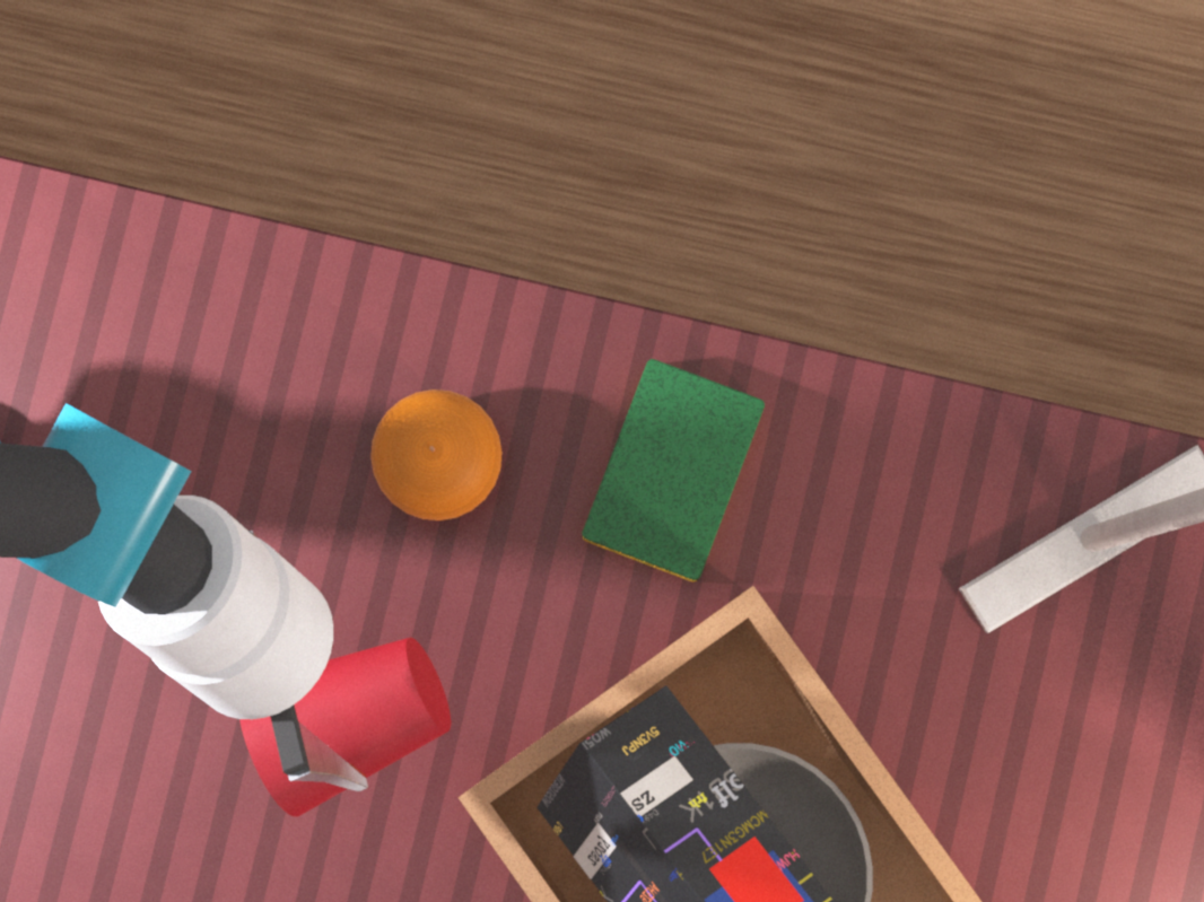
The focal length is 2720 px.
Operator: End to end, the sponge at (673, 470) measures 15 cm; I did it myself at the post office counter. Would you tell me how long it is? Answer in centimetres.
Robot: 15 cm
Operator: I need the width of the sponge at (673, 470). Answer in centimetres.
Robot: 10 cm
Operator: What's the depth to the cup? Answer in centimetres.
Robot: 185 cm
